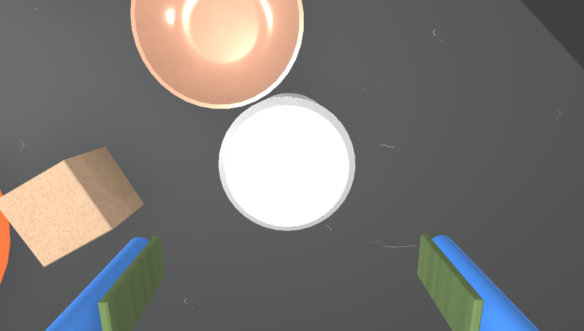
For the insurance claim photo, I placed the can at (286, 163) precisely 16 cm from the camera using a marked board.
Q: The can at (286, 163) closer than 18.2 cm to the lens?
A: yes
